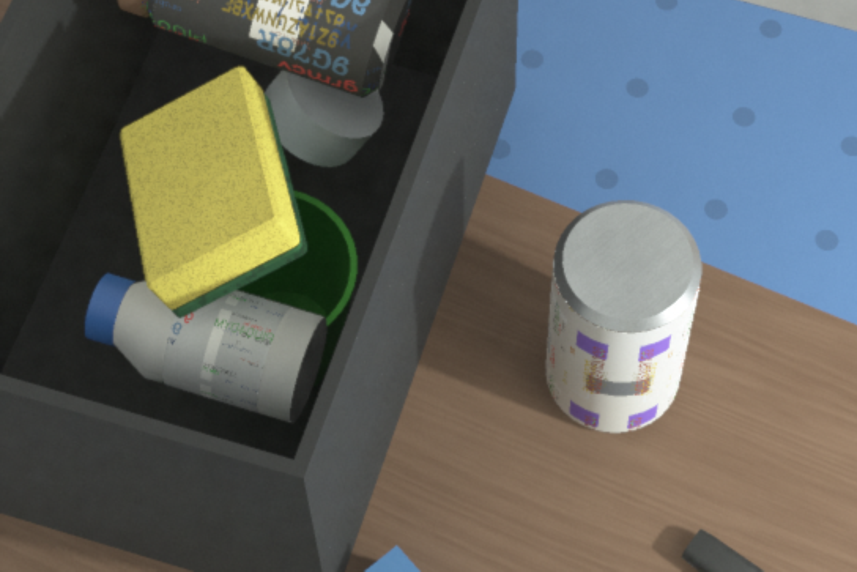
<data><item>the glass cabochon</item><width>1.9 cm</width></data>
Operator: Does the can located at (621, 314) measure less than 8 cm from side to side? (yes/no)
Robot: Yes.
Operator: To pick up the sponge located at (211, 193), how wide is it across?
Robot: 7 cm.
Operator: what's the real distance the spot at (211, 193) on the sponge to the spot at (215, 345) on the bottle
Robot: 7 cm.
